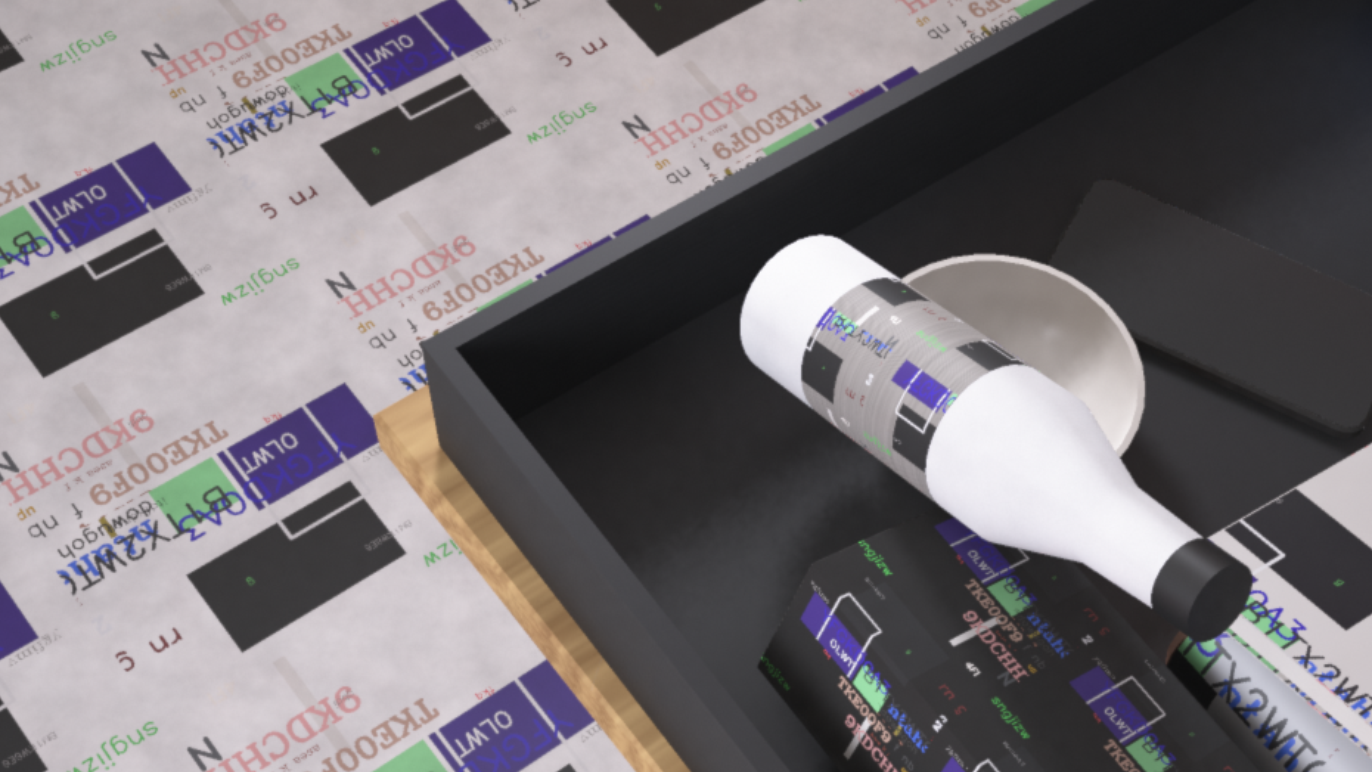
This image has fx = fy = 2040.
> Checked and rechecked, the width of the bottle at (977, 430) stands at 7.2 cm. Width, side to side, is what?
7.2 cm.
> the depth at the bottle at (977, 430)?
87.6 cm.
